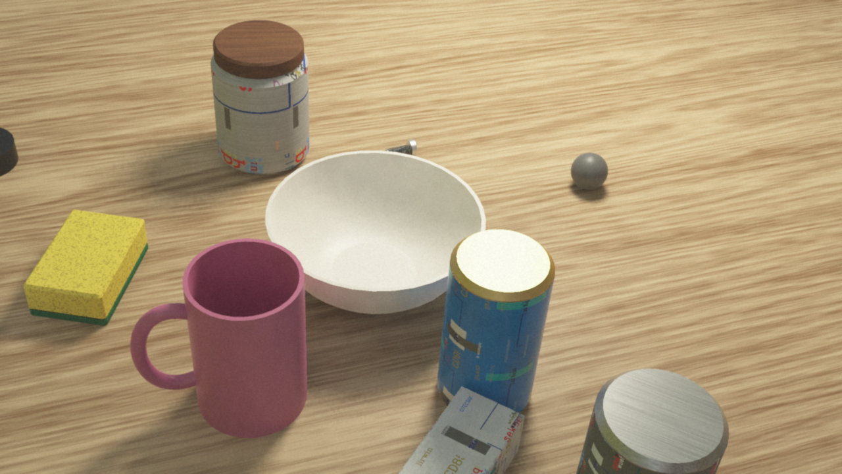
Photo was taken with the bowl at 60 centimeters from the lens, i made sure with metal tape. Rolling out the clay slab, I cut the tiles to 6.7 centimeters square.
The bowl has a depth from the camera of 60 centimeters.
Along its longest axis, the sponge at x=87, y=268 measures 6.8 centimeters.
